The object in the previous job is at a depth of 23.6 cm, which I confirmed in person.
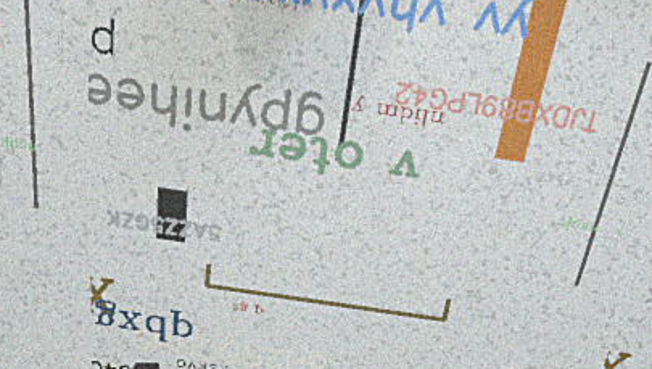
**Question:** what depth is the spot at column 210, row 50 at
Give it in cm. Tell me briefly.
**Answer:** Approximately 19.5 cm.

